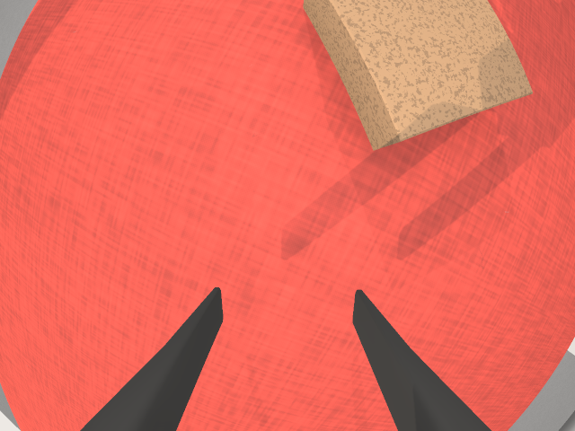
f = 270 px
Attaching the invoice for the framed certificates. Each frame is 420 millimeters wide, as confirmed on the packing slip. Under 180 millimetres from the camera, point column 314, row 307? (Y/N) Y
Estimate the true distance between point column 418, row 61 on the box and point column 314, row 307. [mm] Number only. 133
